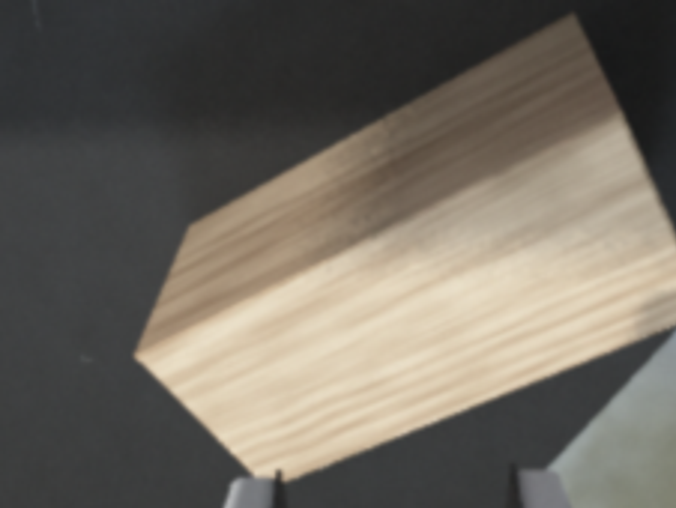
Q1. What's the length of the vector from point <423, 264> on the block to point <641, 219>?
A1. Approx. 39mm.

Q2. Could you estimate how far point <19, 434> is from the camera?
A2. Approx. 260mm.

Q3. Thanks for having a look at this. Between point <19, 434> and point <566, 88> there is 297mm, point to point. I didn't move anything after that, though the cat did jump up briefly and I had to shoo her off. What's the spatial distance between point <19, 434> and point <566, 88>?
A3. 297mm.

